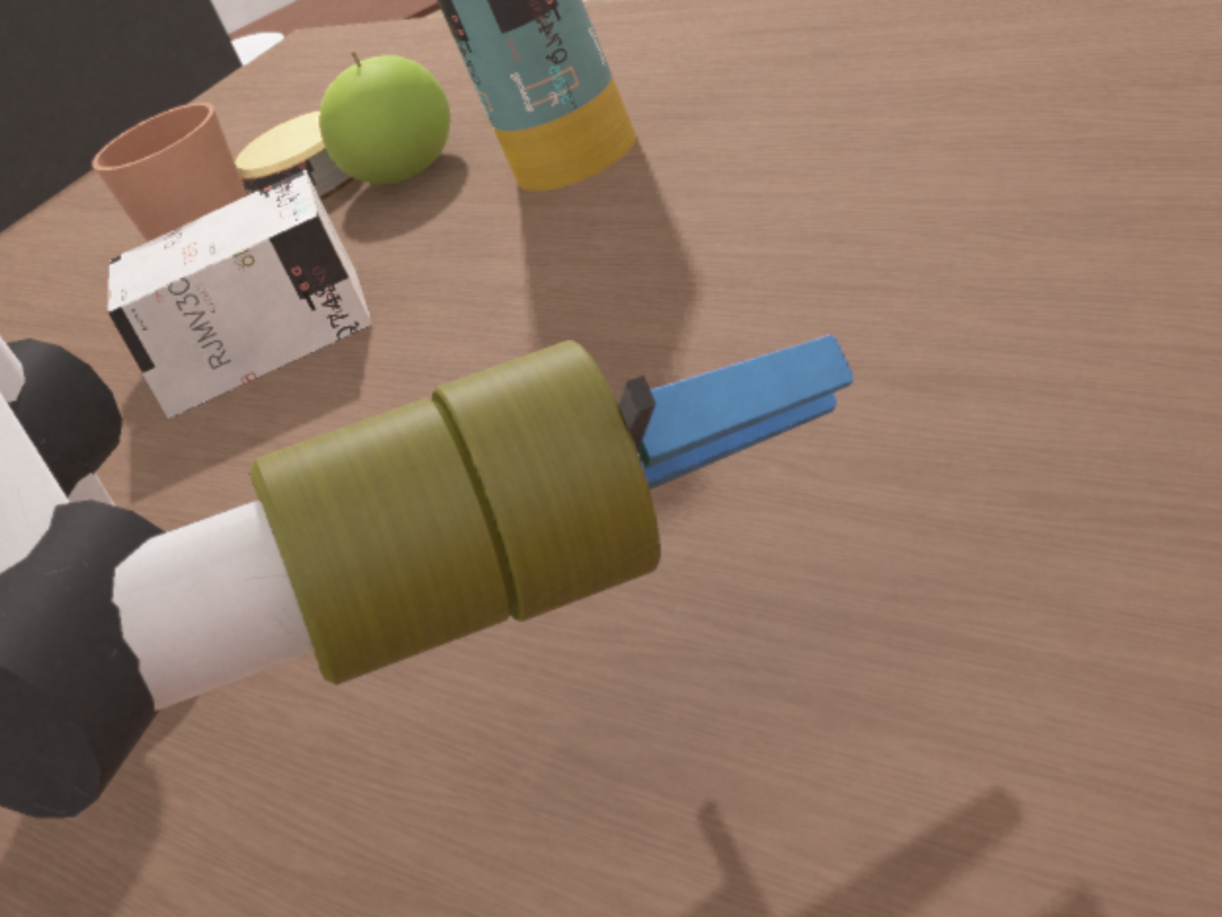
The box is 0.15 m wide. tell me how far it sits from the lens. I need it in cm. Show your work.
True size: about 15.0 cm (your figure)
Edge pixels: (125, 345), (342, 245)
Apparent size = sqrt((342 - 125)^2 + (345 - 245)^2) = 239 px
Focal length: about 1880 px
Distance from the camera = focal length * true size / apparent size = 1880 * 15.0 / 239 = 118.0 cm
